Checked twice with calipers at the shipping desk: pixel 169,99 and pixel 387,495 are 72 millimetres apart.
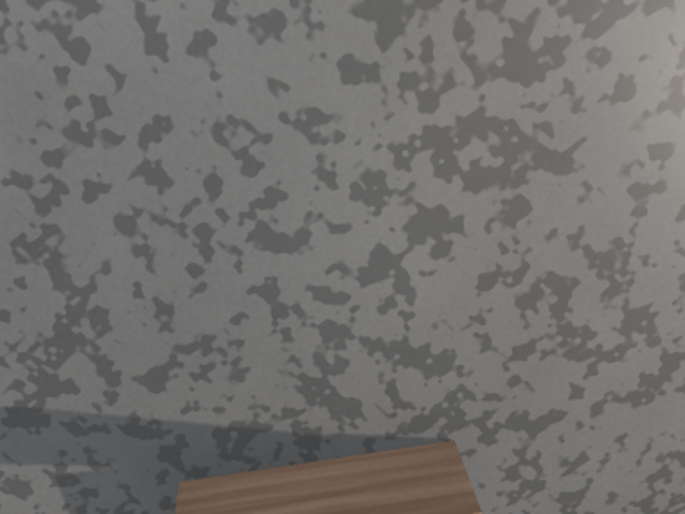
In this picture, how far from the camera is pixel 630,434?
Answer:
~136 millimetres
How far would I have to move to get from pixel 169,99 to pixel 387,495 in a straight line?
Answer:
72 millimetres
